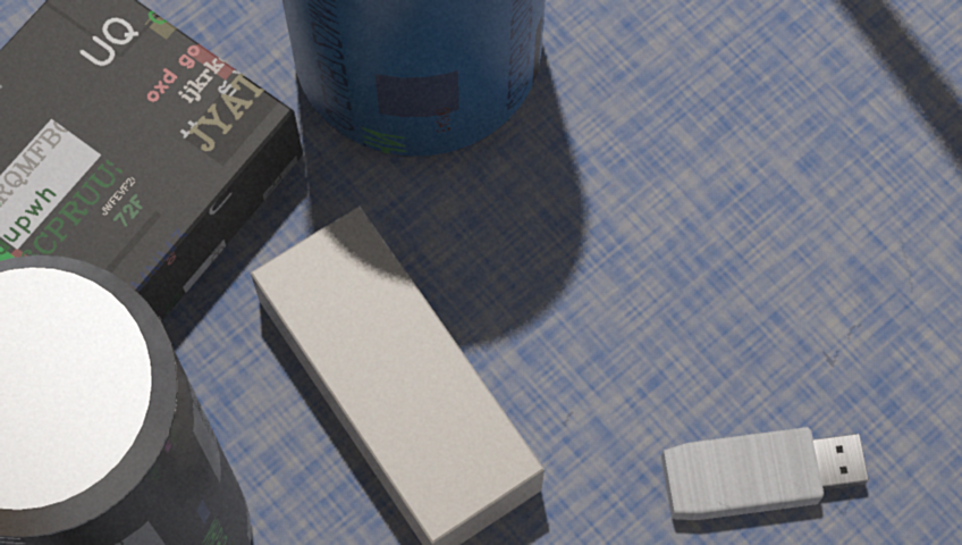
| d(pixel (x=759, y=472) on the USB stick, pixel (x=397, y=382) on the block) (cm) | 9.1 |
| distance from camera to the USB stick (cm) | 47.1 |
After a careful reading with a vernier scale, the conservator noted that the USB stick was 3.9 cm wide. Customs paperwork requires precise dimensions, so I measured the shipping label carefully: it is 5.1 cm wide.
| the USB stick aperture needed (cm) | 3.9 |
